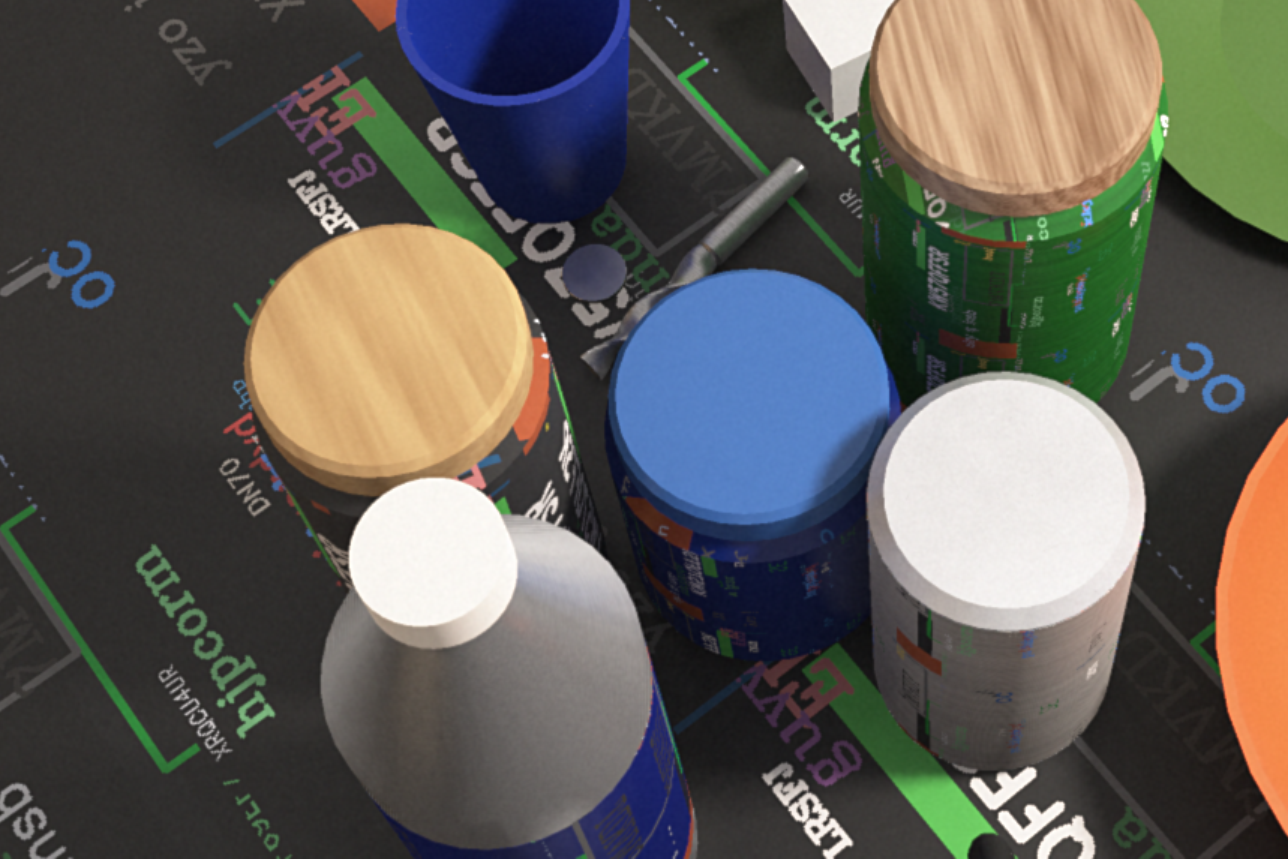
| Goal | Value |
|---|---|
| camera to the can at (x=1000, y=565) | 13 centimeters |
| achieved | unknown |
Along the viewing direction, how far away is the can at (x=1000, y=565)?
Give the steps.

Actual span ≈ 6.2 cm
Edge pixels: (870, 571), (1132, 571)
Apparent span = 1132 − 870 = 262 px
Focal length ≈ 2430 px
Depth = focal length × actual span / apparent span = 2430 × 6.2 / 262 = 57.5 cm
